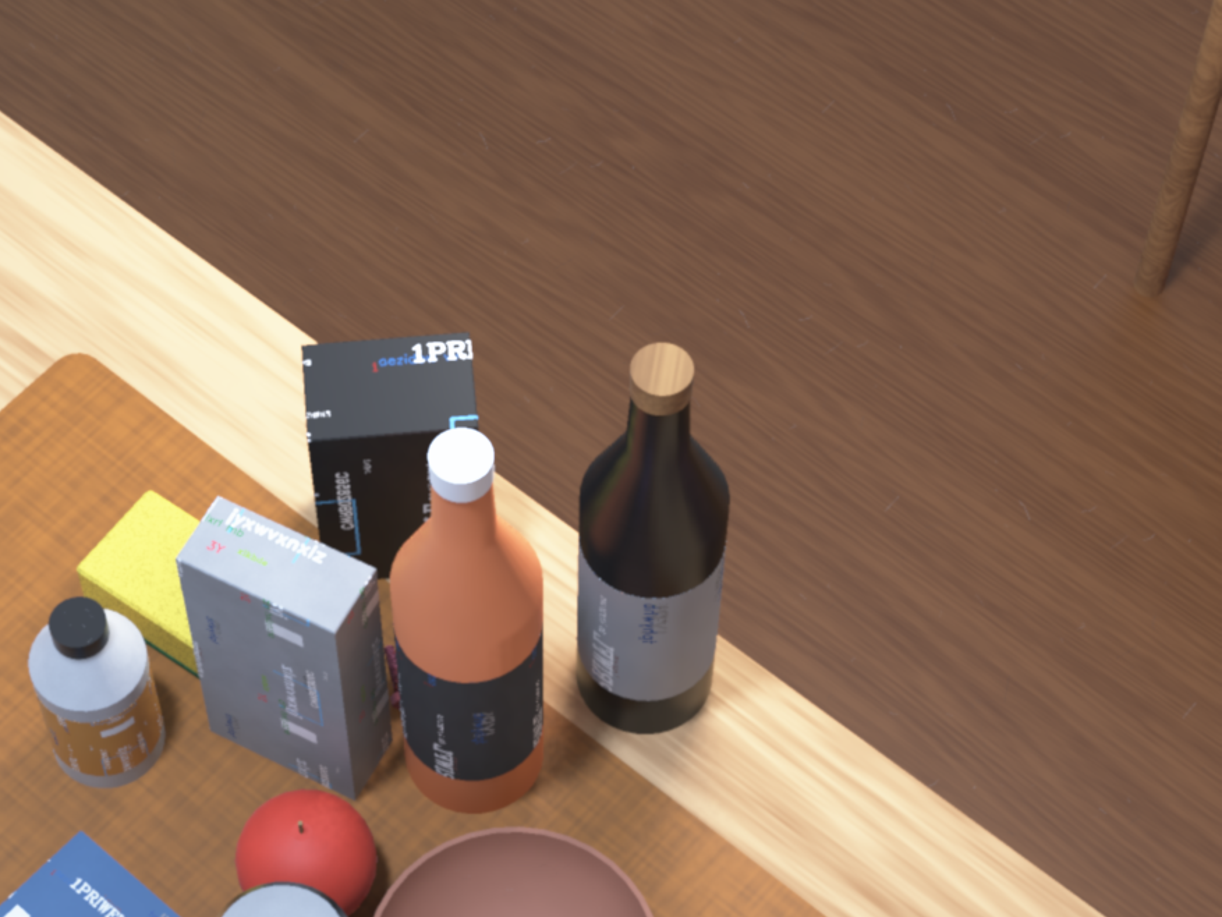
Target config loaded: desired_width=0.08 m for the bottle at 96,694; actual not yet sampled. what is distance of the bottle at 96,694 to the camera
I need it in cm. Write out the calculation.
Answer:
Physical size ≈ 6.0 cm
Opposite edges: (41, 707), (152, 675)
Apparent size = √((152 − 41)² + (707 − 675)²) = 116 px
Focal length ≈ 3050 px
Depth = focal length × physical size / apparent size = 3050 × 6.0 / 116 = 157.8 cm
